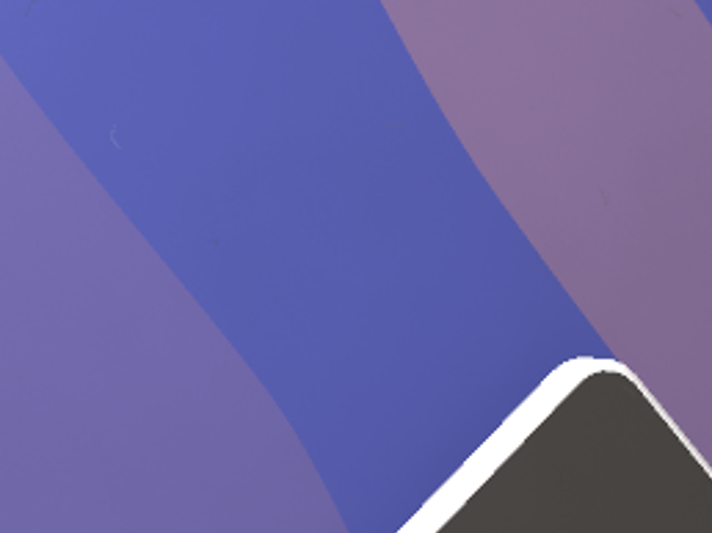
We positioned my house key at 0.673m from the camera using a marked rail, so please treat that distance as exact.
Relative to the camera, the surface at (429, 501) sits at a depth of 0.184m.
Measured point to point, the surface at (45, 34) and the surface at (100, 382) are 0.057m apart.
